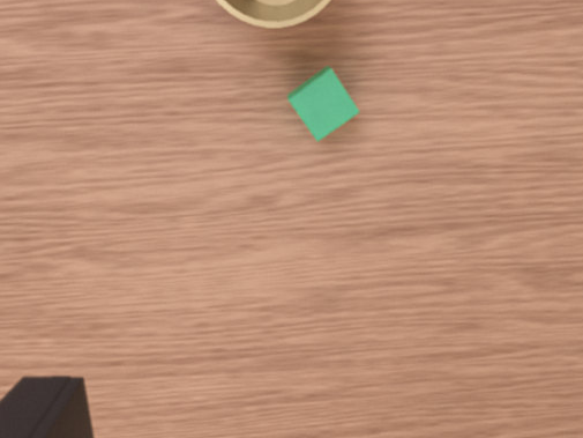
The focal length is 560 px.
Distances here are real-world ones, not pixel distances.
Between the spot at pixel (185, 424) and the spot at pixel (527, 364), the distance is 30 cm.
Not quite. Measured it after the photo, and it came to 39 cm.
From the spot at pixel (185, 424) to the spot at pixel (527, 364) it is 39 cm.
